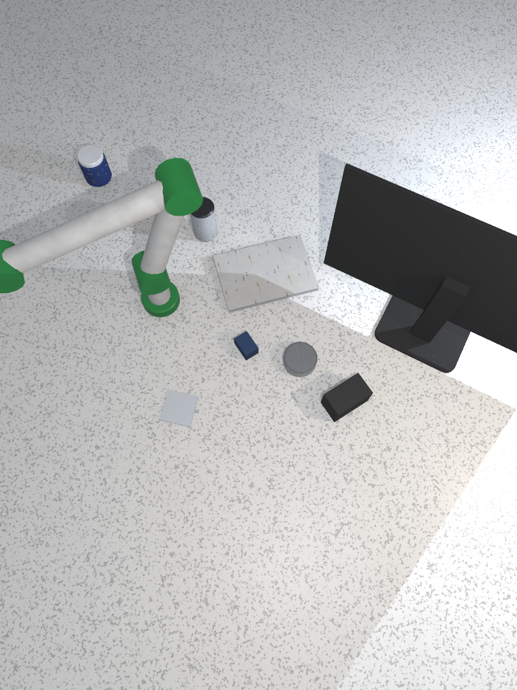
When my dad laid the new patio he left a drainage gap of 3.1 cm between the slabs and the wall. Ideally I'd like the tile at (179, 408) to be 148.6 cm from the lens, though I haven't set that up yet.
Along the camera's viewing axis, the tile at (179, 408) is 136 cm out.
